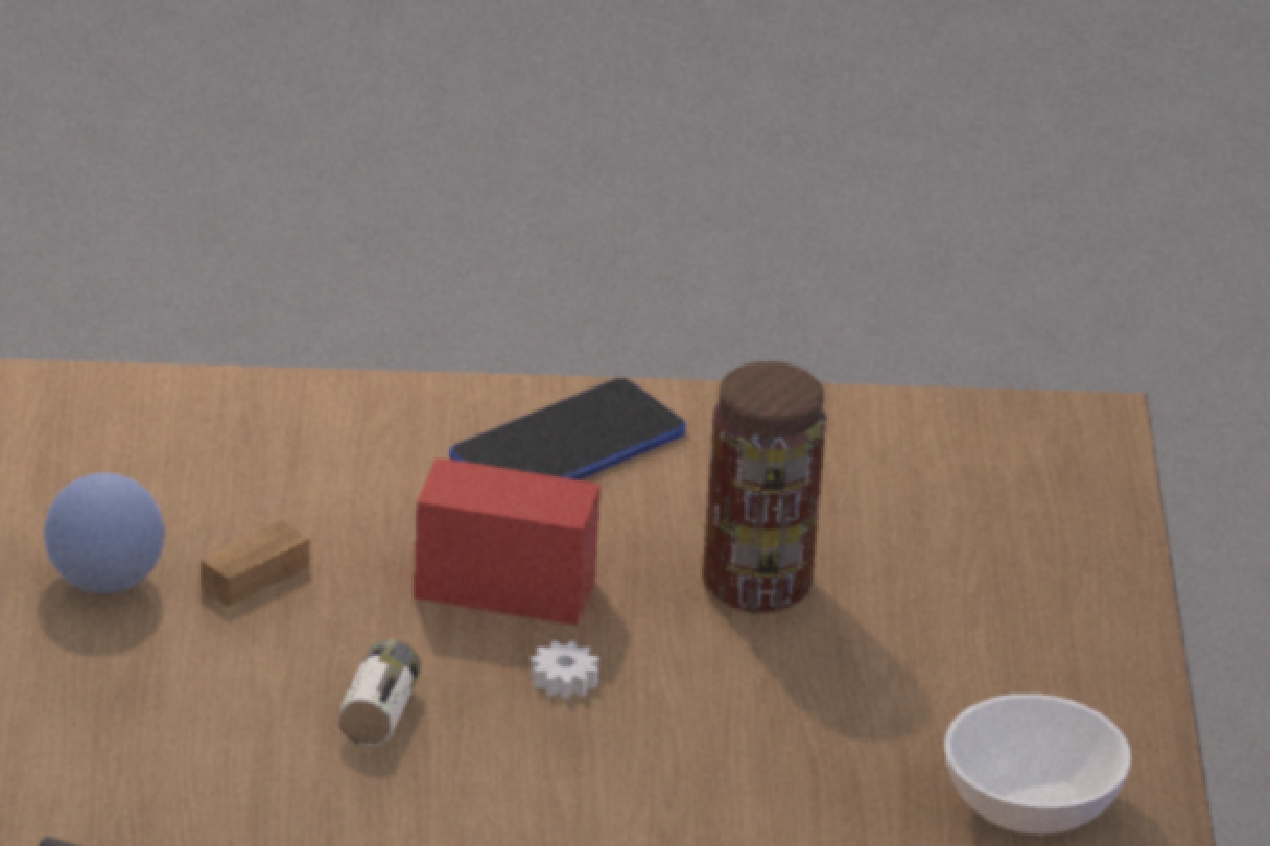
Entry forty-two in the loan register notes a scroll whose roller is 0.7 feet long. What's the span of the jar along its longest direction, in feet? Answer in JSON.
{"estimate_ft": 0.5}
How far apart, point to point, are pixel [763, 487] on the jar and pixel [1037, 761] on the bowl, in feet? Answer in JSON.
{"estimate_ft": 0.7}
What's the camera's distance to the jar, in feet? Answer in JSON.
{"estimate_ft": 11}
